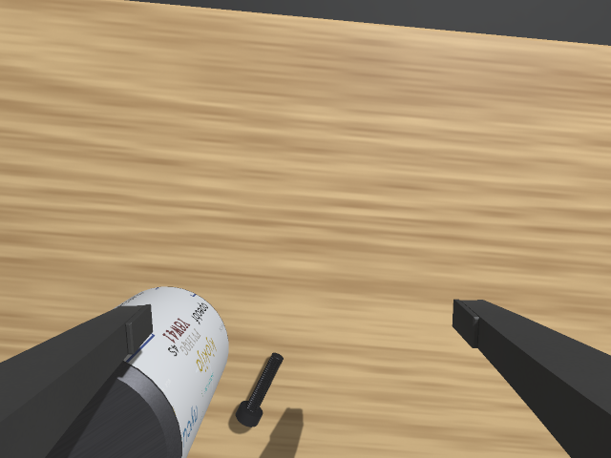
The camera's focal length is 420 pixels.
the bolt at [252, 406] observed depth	25.4cm
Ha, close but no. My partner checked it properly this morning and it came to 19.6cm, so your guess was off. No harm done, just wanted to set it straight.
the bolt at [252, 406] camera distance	19.6cm
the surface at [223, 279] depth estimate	19.9cm
